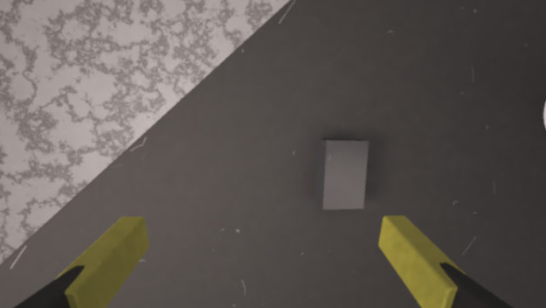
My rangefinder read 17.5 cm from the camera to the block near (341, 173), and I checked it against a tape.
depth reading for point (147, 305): 18.5 cm.
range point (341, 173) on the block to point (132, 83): 76.2 cm.
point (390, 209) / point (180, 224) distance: 18 cm.
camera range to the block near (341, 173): 17.5 cm.
